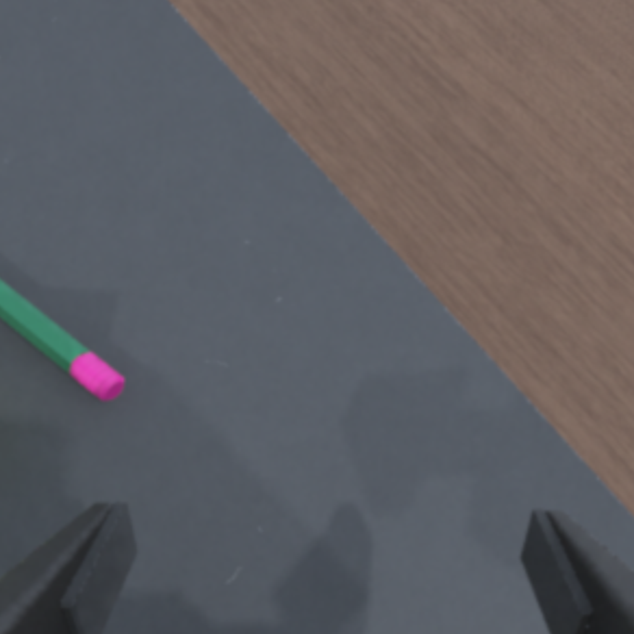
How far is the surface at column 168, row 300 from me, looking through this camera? approximately 19.1cm
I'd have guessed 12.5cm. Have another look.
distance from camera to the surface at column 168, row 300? approximately 19.1cm
